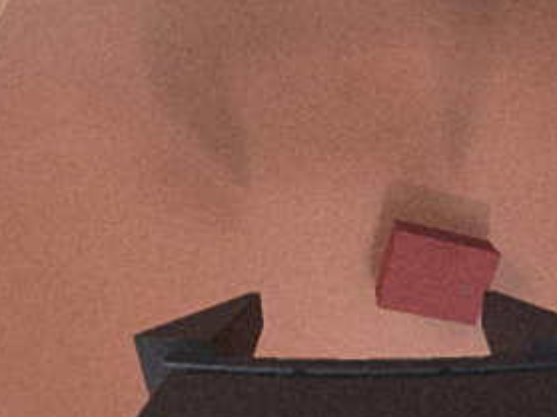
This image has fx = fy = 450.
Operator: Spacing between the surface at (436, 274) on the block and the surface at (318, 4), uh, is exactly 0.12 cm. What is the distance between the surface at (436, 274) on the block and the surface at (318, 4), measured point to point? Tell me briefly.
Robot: That 0.12 cm doesn't fit this picture. I'd estimate 0.123 m.
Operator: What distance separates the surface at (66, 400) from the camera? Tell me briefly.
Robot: About 0.249 m from the camera.
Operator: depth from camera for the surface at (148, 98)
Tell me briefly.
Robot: The depth is 0.194 m.
